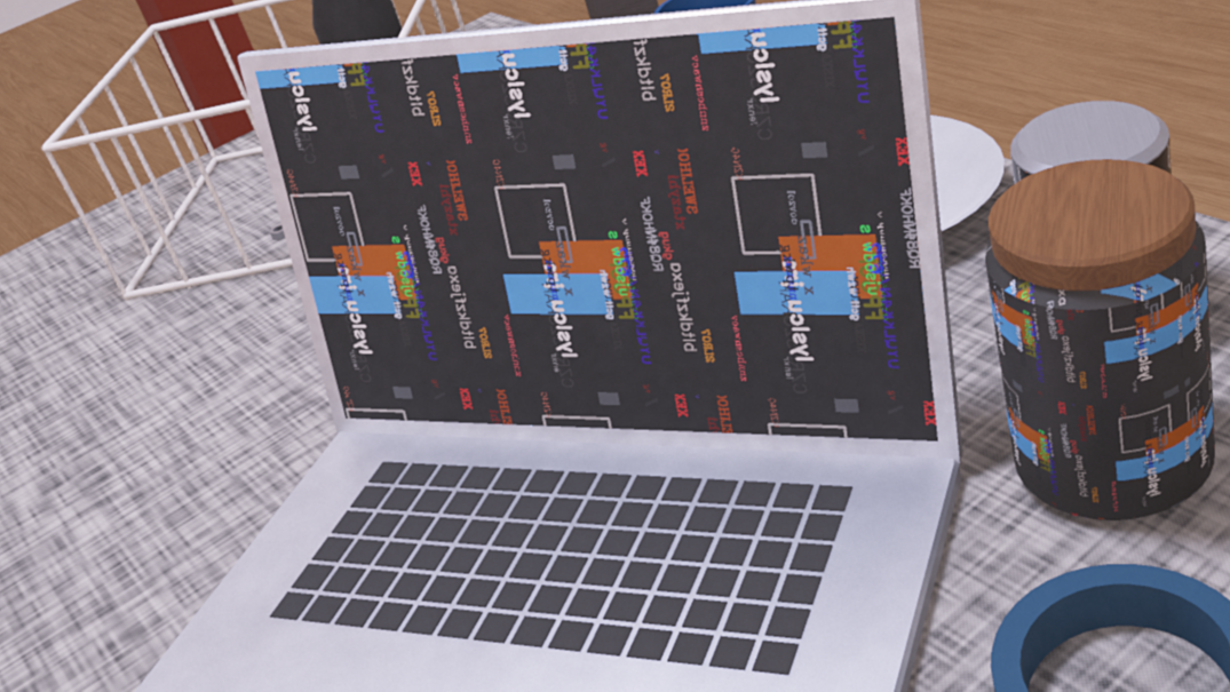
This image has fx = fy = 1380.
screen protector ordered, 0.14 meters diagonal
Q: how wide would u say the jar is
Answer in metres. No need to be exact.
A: Approximately 0.08 meters
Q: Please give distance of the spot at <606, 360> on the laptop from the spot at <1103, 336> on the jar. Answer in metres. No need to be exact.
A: Approximately 0.25 meters
